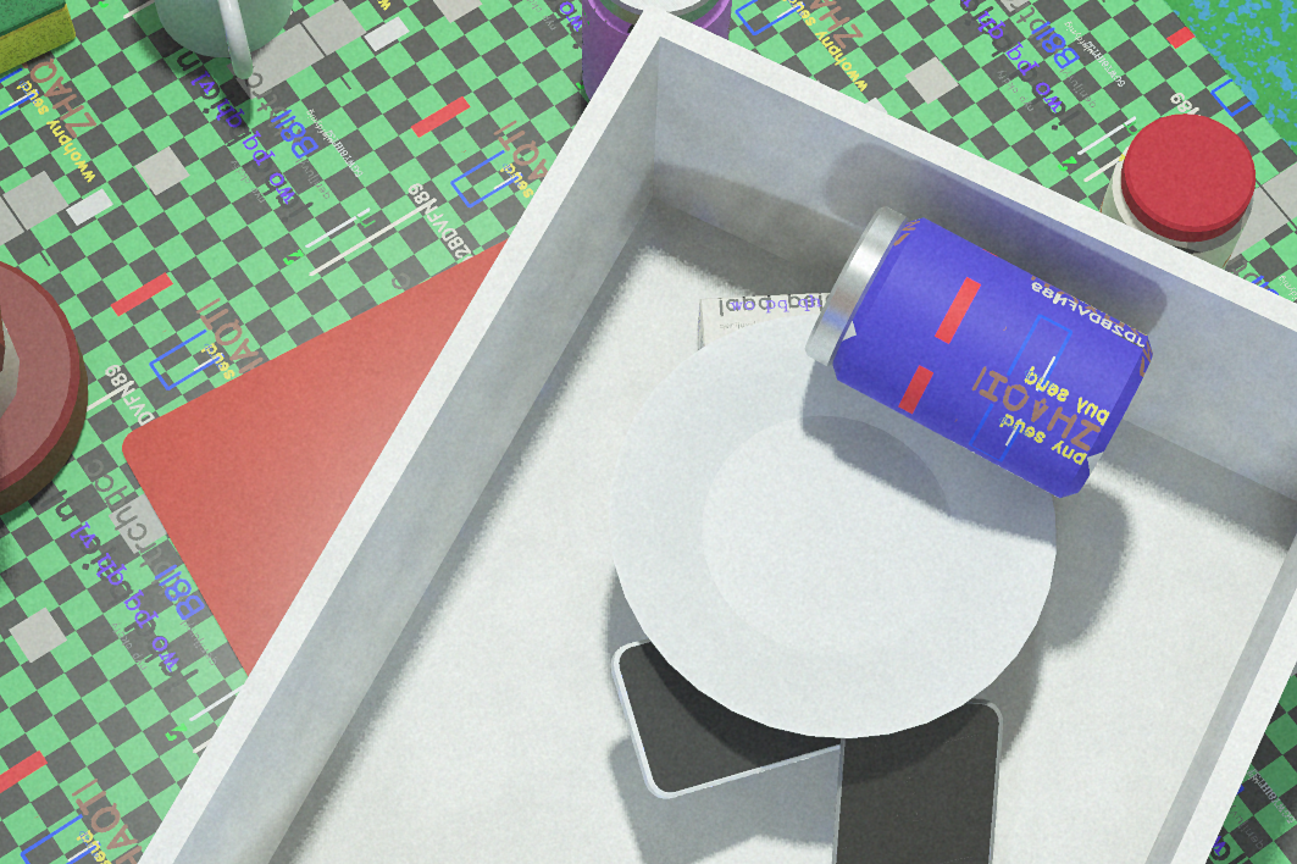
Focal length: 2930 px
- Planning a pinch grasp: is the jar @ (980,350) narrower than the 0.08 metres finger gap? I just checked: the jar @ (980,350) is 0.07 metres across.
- yes
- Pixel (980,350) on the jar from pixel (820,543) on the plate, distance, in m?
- 0.11 metres
